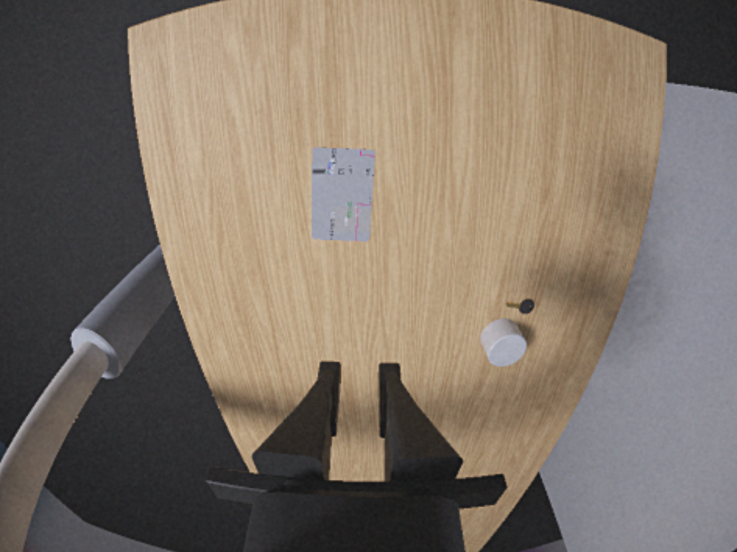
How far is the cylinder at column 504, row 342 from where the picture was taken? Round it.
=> 35 centimetres
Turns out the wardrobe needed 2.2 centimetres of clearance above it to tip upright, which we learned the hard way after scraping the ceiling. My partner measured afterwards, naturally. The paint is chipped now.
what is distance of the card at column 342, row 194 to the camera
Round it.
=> 30 centimetres
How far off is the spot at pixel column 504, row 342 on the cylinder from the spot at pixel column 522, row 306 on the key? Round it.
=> 5 centimetres
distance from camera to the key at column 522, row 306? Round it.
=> 37 centimetres
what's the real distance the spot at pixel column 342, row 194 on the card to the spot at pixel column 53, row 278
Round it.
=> 169 centimetres
